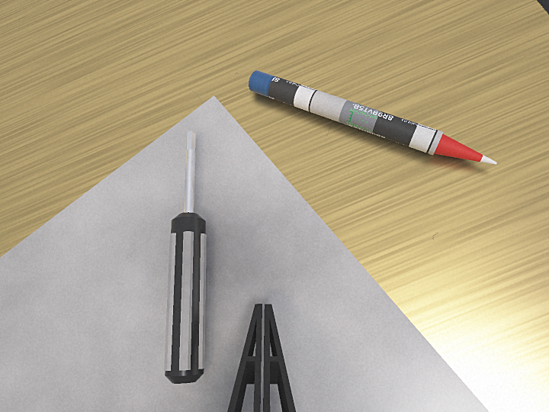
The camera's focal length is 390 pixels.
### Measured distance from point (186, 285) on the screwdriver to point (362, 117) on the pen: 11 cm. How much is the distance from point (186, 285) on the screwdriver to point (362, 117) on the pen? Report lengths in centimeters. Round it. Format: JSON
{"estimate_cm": 11}

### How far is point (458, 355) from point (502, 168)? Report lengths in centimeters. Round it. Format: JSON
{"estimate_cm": 8}

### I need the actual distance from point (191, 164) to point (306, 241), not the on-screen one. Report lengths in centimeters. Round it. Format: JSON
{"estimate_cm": 7}

